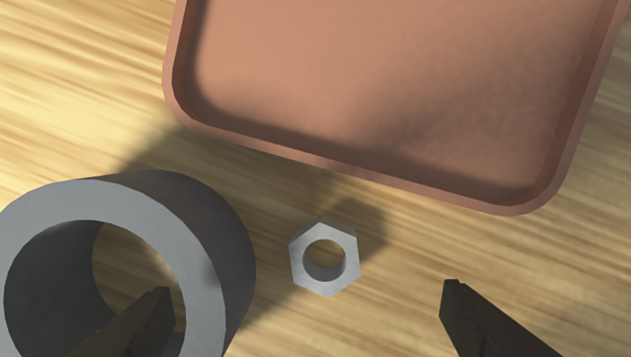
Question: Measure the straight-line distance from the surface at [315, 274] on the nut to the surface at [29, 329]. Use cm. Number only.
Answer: 12.6

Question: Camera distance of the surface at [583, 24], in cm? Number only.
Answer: 14.8

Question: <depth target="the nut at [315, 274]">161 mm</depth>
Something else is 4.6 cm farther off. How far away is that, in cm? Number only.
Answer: 20.7

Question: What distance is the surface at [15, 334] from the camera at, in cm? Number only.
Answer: 13.5

